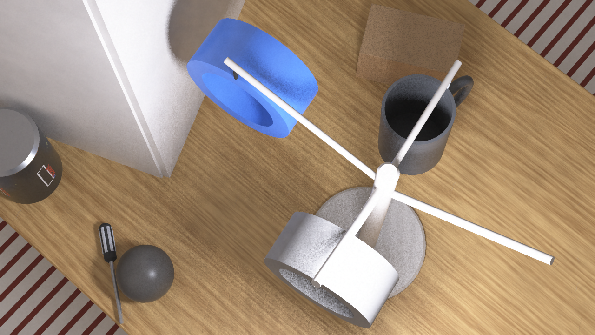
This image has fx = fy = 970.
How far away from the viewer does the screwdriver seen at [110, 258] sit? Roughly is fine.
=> about 103 centimeters
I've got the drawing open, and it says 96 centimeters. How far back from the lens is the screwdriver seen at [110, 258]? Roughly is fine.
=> 96 centimeters
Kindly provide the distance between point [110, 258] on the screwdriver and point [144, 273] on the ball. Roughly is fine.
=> about 6 centimeters
